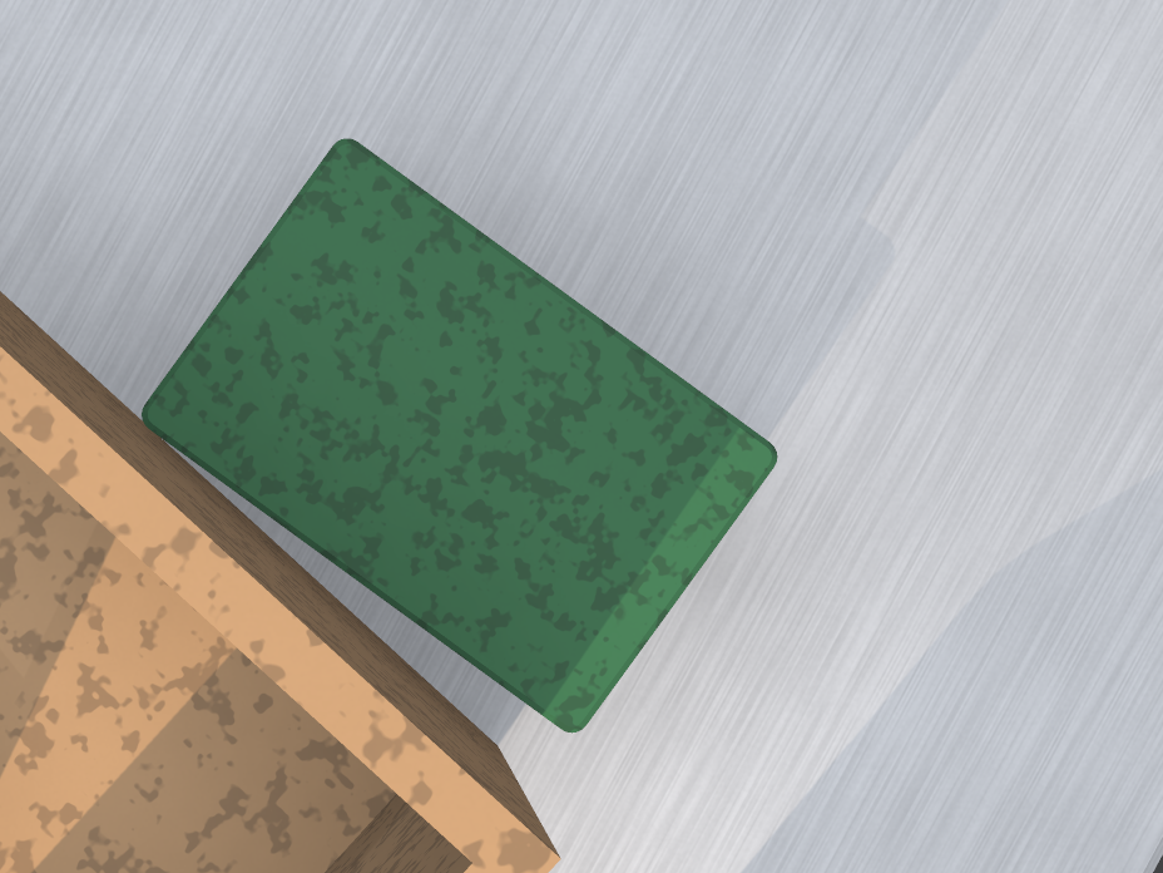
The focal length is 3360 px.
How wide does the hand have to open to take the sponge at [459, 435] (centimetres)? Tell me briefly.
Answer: 5.5 cm wide.
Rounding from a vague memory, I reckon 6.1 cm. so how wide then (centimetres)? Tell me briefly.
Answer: Somewhere near 5.5 cm.
